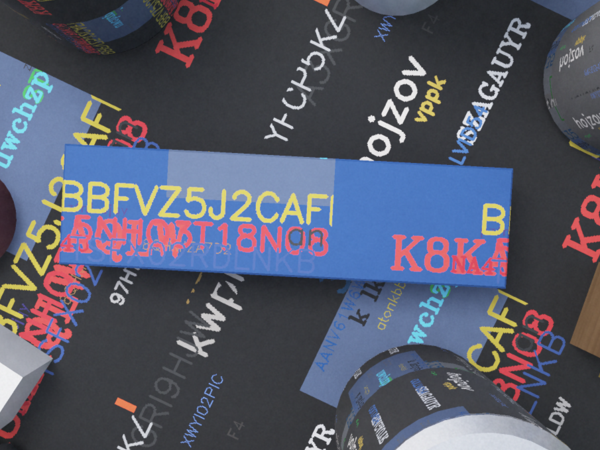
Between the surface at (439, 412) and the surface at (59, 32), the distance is 20 cm.
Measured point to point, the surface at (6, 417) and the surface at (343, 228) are 17 cm apart.
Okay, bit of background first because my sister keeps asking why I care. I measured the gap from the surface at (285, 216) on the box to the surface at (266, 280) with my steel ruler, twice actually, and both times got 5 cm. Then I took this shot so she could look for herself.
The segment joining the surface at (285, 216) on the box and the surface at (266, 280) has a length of 5 cm.
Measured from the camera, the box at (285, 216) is 26 cm away.
